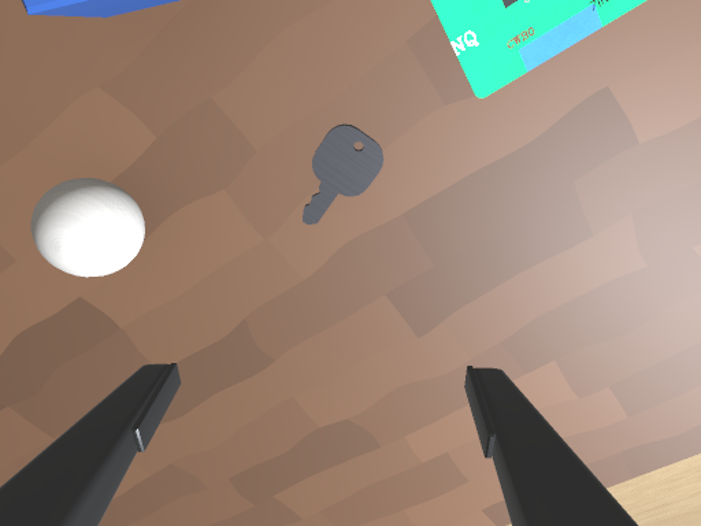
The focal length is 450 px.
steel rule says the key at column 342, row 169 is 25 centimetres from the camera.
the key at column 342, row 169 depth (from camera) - 25 centimetres
